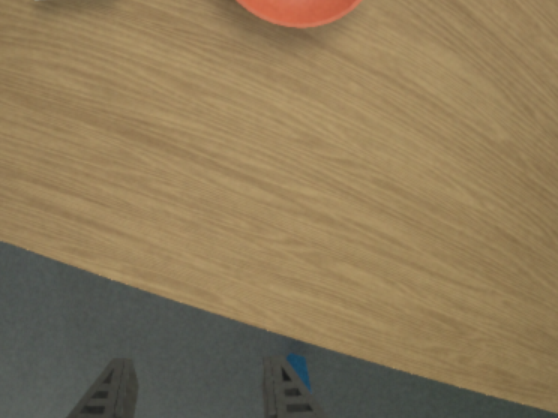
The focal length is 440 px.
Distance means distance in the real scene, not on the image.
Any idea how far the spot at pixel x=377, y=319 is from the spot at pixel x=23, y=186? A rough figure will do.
About 40 centimetres apart.
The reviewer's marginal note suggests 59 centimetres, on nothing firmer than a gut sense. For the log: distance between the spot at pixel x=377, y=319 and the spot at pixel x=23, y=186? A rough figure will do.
Around 40 centimetres.
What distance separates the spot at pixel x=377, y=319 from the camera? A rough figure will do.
Somewhere near 49 centimetres.
